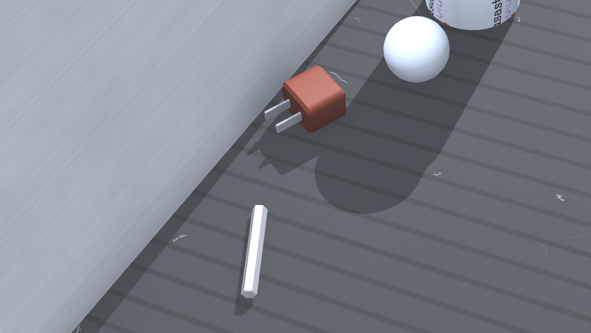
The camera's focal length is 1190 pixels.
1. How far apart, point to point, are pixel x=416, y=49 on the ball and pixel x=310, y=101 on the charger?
They're about 7 cm apart.
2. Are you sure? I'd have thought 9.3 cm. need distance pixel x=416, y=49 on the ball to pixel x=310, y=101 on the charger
Around 7 cm, point to point.
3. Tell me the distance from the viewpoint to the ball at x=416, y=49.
About 70.1 cm.
